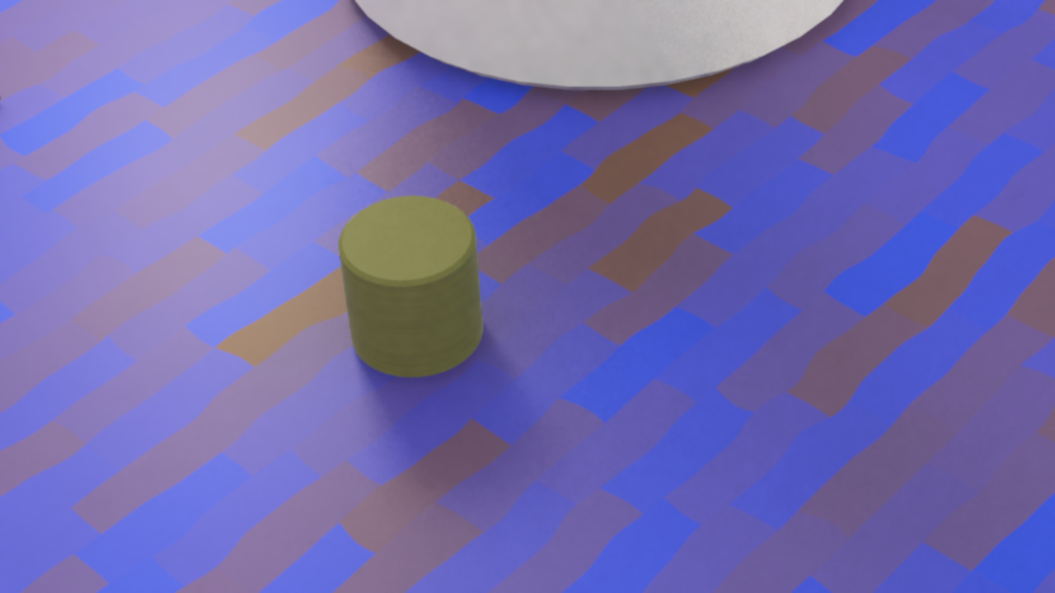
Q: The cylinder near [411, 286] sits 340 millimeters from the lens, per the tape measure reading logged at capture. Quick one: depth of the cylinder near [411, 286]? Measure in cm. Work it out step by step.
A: Depth ≈ 34.0 cm (as stated)
So the depth is 34.0 cm.
